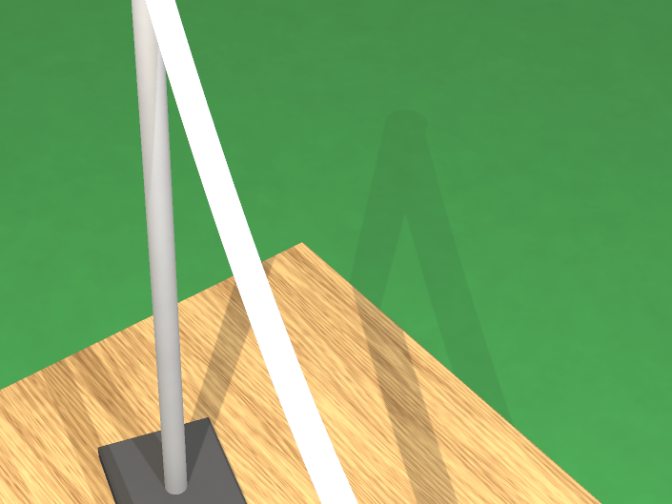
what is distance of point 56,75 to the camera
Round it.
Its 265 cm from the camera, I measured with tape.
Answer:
265 cm
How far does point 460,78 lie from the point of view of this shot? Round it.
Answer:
270 cm
